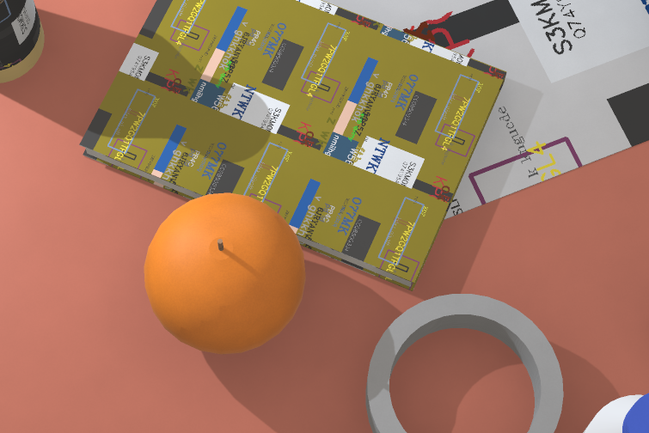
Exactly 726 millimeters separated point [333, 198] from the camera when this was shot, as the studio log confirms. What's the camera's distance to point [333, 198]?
726 millimeters

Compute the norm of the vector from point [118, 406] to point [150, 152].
121 millimeters

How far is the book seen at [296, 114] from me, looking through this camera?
741 millimeters

